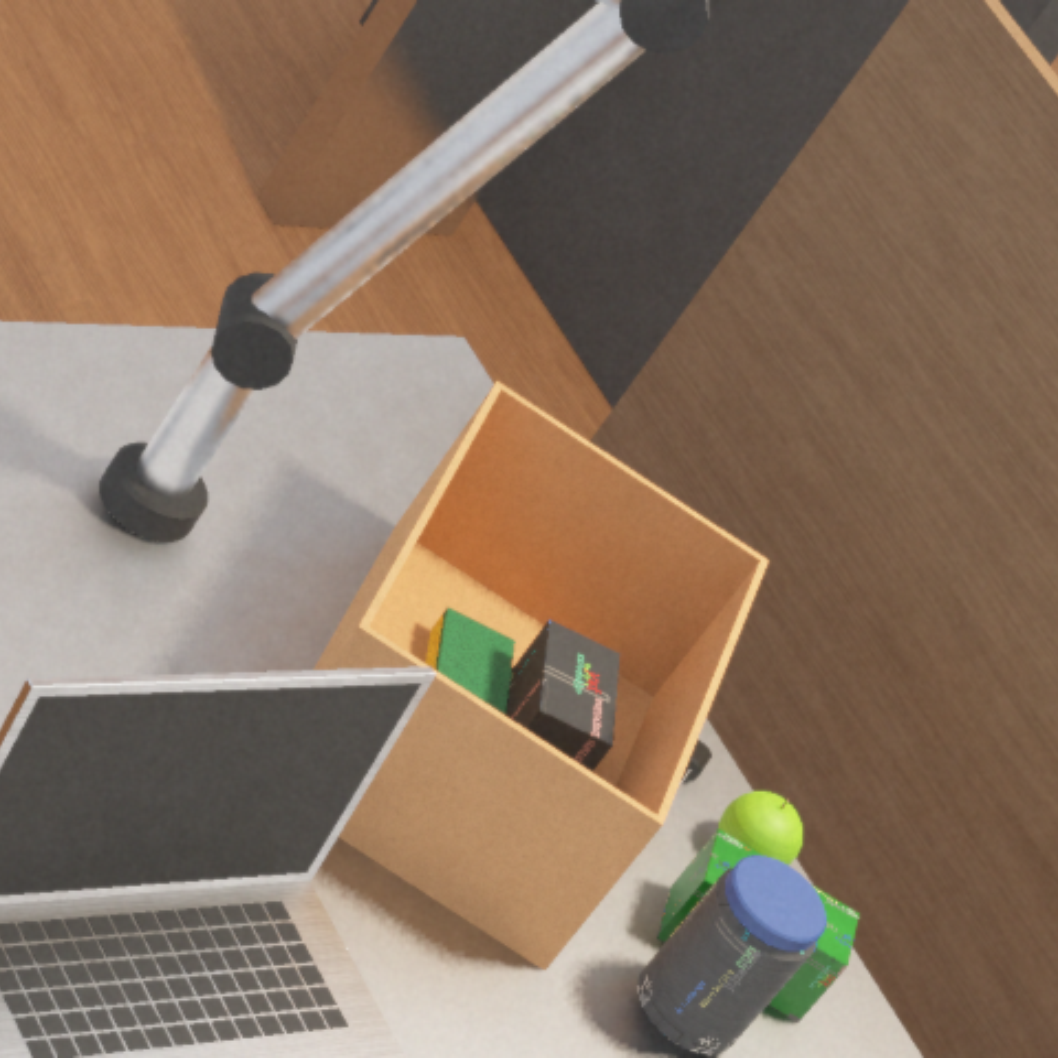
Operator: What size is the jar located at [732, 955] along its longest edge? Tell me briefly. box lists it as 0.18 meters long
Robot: 0.18 meters.
